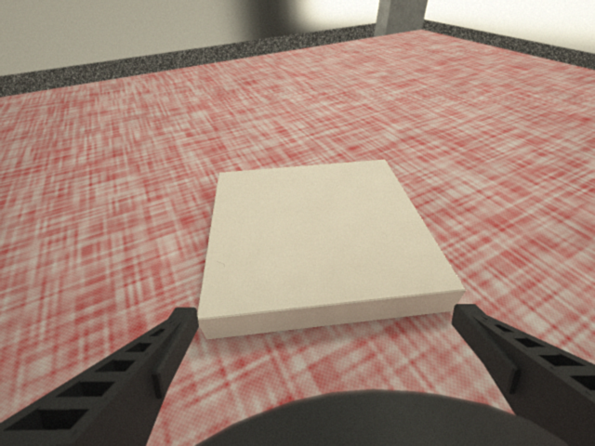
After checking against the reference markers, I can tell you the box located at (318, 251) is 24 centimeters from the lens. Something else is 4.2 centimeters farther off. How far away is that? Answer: It works out to 28.2 centimeters.
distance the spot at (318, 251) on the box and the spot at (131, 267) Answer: It comes to 17.7 centimeters.
